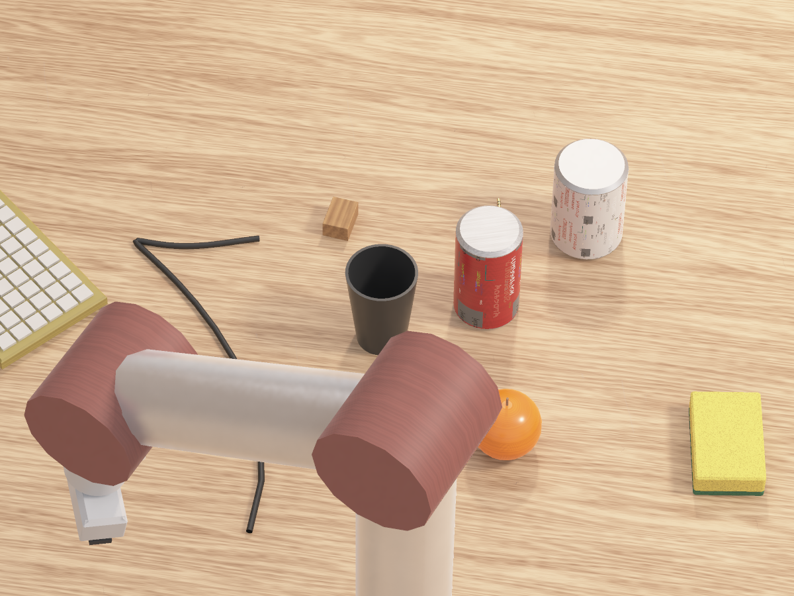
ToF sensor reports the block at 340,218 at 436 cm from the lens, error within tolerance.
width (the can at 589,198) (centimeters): 9
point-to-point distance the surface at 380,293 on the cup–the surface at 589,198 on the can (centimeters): 29
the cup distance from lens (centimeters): 426
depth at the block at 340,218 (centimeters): 436
